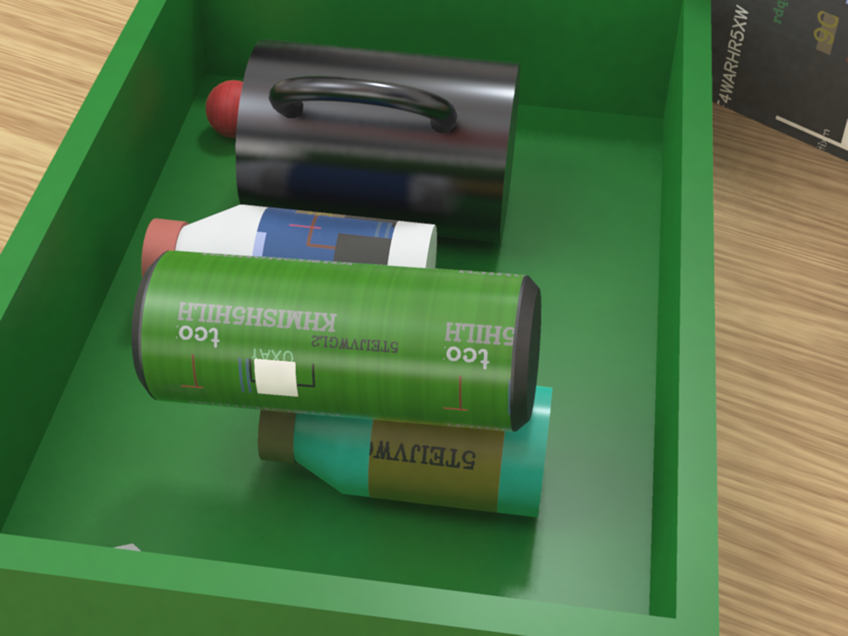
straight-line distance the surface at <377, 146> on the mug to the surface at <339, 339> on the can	15.3 cm
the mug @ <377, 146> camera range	60 cm
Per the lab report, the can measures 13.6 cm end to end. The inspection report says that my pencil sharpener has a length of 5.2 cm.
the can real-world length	13.6 cm
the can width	5.2 cm
